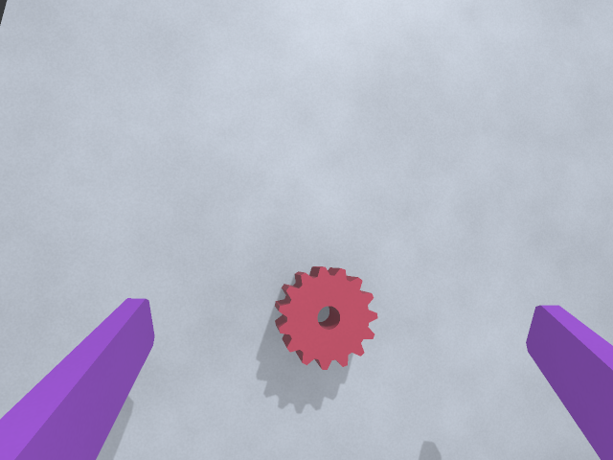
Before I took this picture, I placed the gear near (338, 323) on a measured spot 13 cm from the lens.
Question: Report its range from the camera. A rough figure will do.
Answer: 13 cm

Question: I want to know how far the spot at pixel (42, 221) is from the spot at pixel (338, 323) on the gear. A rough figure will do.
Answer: roughly 10 cm

